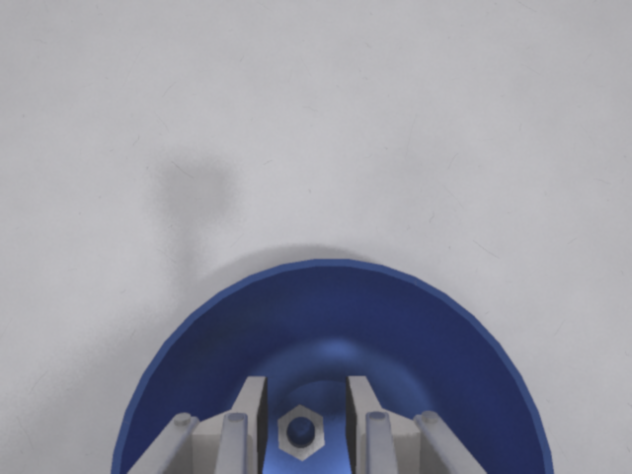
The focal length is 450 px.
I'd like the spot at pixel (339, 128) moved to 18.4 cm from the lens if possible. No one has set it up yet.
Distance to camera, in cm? 25.2 cm
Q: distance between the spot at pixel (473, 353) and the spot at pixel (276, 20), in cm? 22.2 cm
